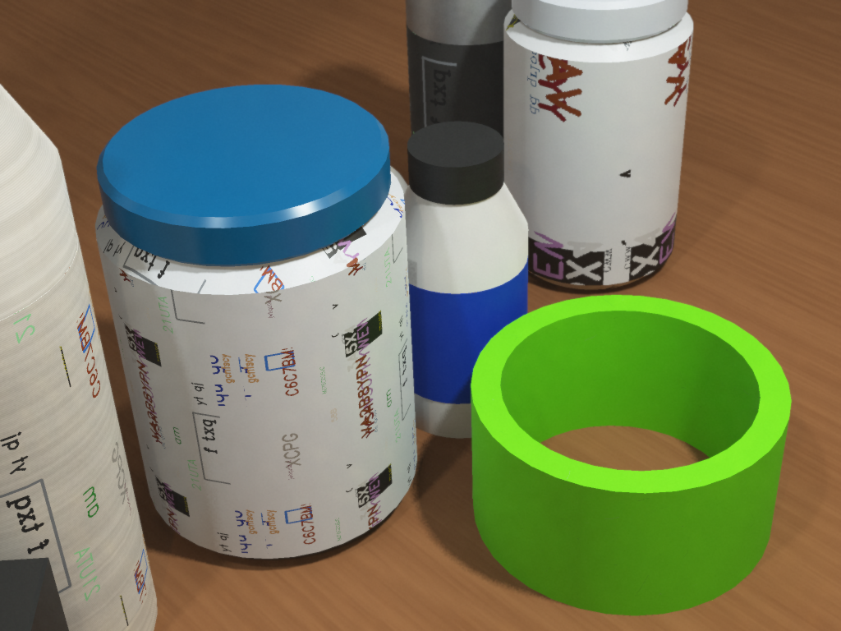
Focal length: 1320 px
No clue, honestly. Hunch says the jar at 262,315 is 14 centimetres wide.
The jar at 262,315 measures 8 centimetres across.
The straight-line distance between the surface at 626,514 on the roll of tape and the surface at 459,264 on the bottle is 10 centimetres.
